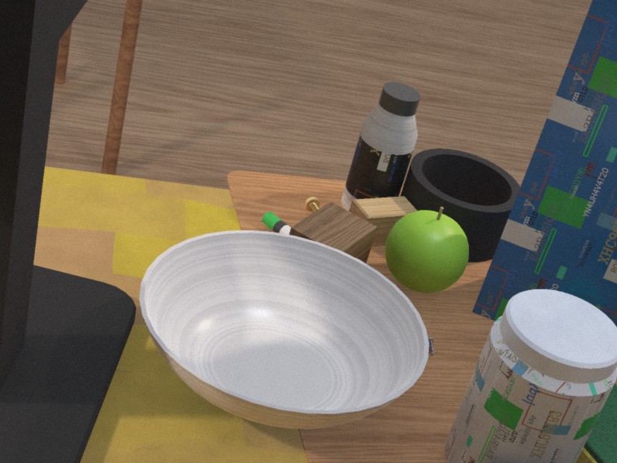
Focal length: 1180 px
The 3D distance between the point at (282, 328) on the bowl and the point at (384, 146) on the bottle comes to 19.3 cm.
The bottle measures 4.2 cm across.
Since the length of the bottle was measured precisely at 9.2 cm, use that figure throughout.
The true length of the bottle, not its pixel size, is 9.2 cm.
